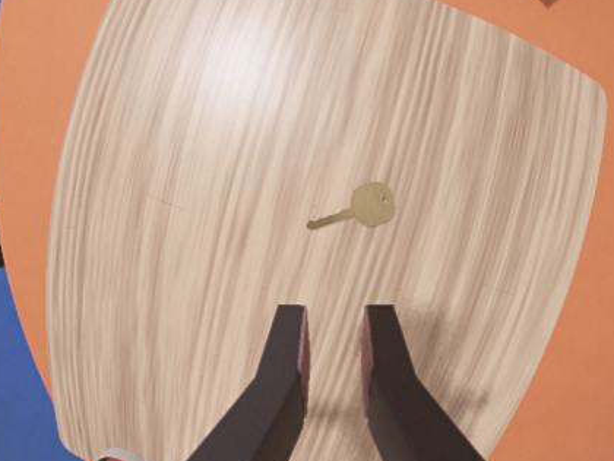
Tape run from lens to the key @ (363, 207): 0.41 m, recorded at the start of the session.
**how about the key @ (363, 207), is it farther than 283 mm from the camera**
Yes.

